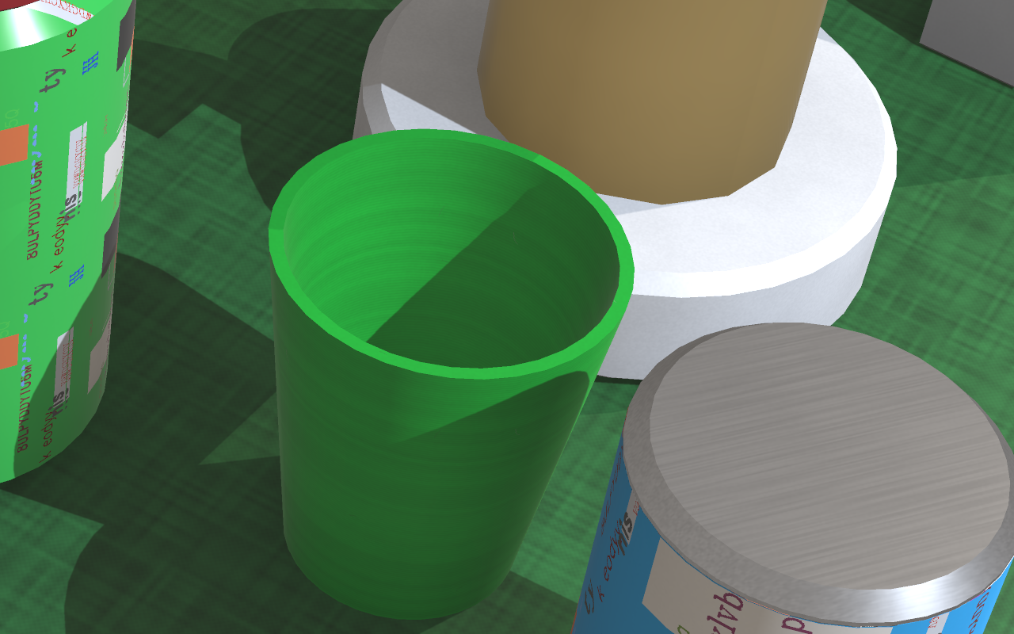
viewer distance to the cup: 621 millimeters
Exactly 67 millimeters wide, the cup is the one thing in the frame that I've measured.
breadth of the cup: 67 millimeters
